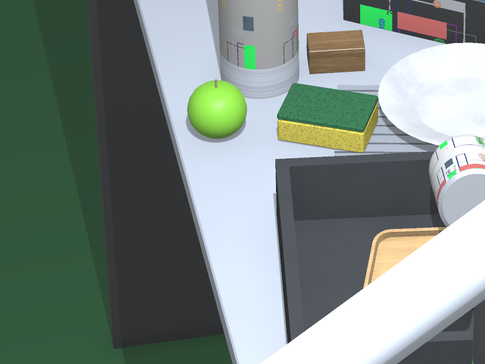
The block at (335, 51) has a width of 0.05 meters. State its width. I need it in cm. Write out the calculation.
Actual size = 5.0 cm (from the question)
So the width is 5.0 cm.
